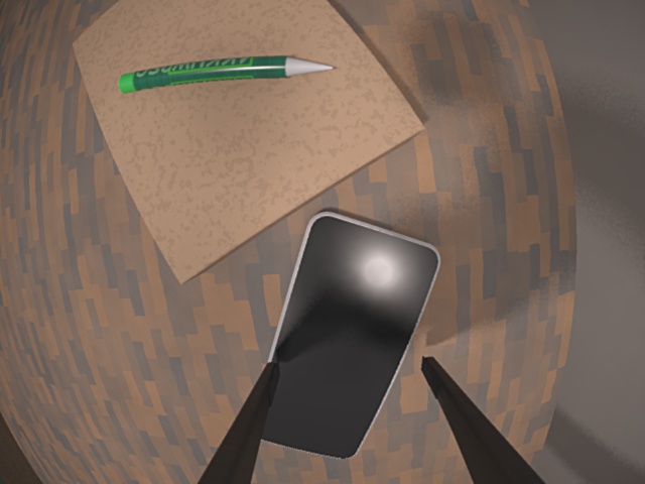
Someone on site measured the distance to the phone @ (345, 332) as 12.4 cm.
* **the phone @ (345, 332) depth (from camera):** 12.4 cm.
